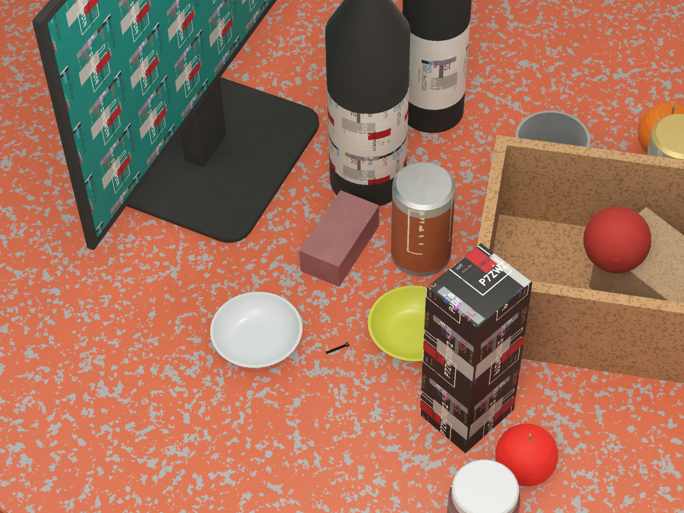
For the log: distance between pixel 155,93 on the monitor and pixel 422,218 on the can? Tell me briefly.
Somewhere around 0.3 m.
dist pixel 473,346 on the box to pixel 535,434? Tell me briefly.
Just about 0.15 m.
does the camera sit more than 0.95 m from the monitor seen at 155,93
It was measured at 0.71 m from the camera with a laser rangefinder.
No.
